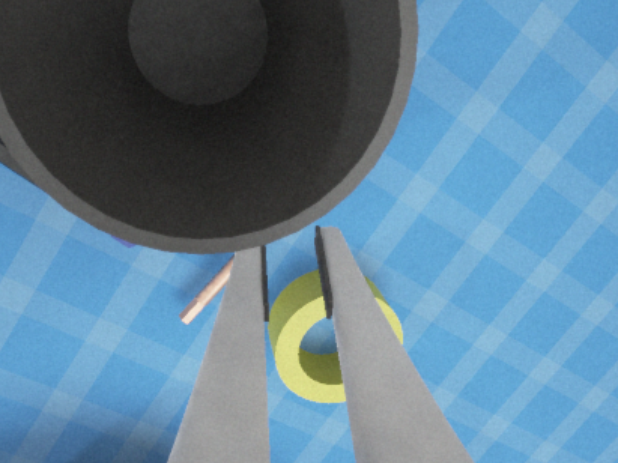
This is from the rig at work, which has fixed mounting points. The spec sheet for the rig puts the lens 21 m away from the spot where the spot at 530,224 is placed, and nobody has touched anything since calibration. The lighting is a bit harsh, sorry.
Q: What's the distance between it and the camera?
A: About 21.3 cm, going by the photo. Is 21 m a typo?
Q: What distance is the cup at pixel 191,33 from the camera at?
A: approximately 15.3 cm
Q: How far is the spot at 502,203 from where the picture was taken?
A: approximately 20.6 cm
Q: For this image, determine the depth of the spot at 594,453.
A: approximately 27.7 cm
